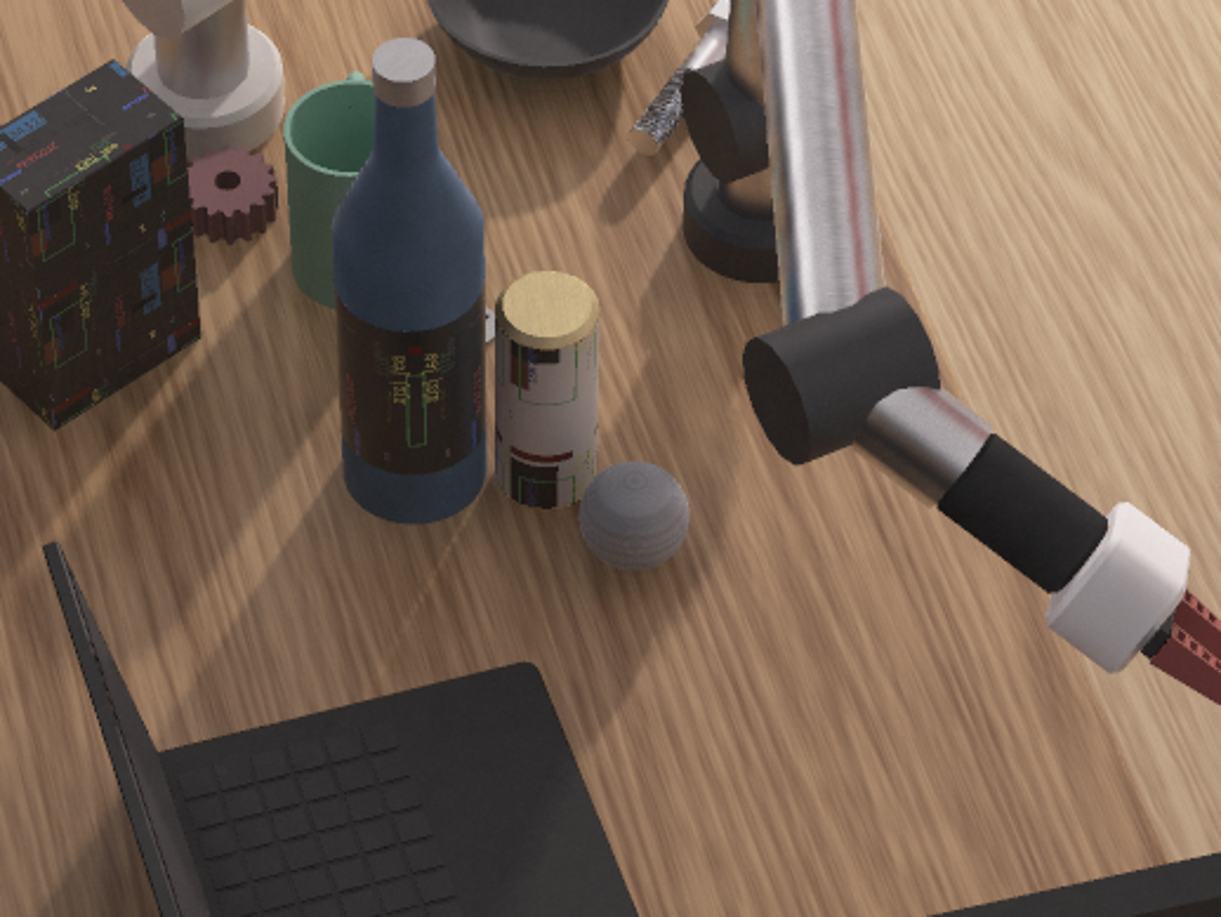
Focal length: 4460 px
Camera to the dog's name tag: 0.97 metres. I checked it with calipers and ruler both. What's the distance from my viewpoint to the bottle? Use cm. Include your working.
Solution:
True span: about 7.4 cm
Edges: (335, 281), (484, 281)
Span in the image = 484 - 335 = 149 px
Depth = focal length * true span / span in the image = 4460 * 7.4 / 149 = 221.5 cm
